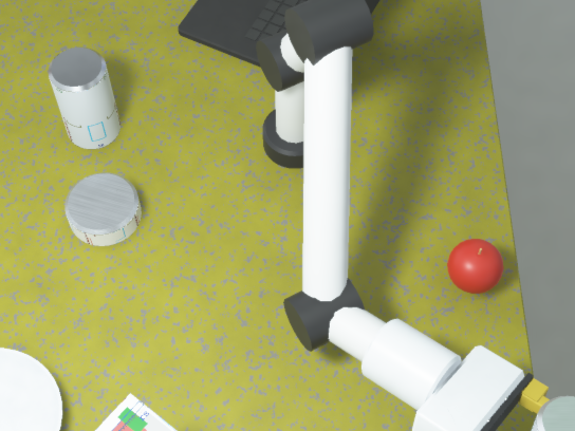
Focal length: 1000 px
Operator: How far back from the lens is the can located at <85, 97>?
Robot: Depth: 114.7 cm.
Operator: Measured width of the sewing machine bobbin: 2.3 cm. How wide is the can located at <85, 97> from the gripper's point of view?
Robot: The can located at <85, 97>: about 6.2 cm.
